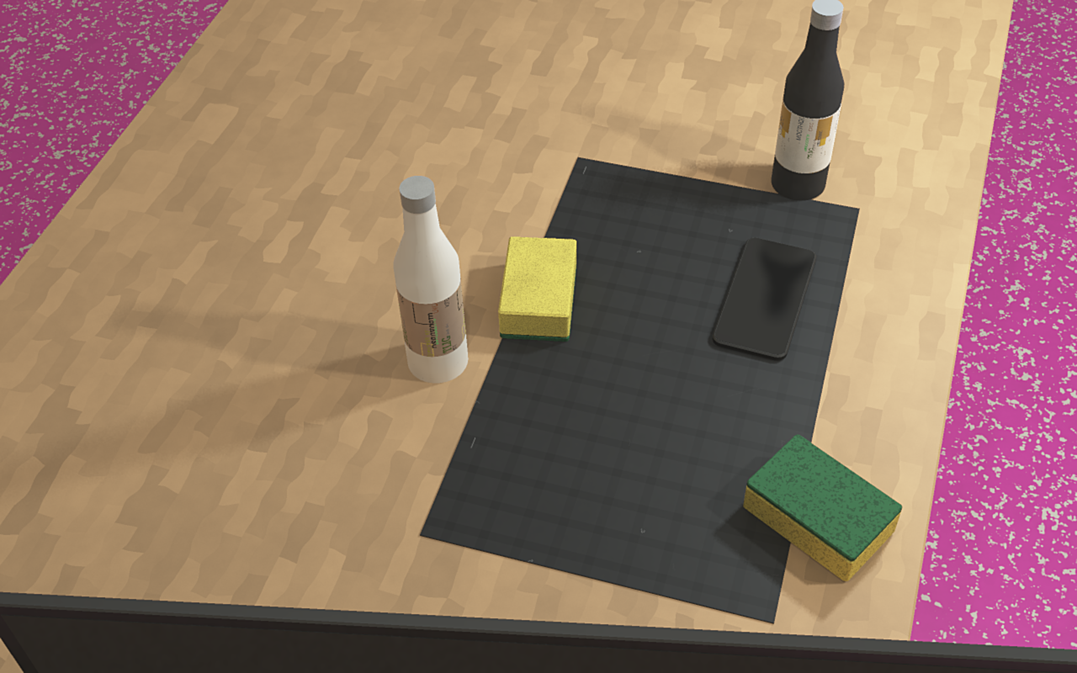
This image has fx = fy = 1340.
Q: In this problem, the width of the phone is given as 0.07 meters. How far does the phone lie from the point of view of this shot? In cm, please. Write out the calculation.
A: Actual size: about 7.0 cm (as stated)
Edges: (729, 287), (800, 309)
Size in the image = sqrt((800 - 729)^2 + (309 - 287)^2) = 74 px
Distance from the camera = focal length * actual size / size in the image = 1340 * 7.0 / 74 = 126.8 cm
